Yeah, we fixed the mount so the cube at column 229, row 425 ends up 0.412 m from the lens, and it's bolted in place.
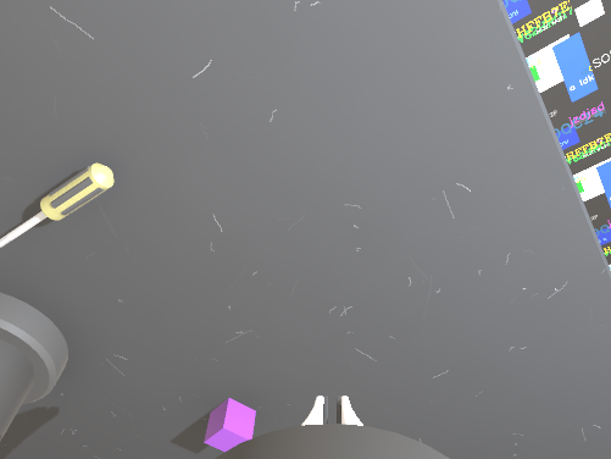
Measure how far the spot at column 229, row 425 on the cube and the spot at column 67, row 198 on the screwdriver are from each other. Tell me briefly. I get 0.227 m.
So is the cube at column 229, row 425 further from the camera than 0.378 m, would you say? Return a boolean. True
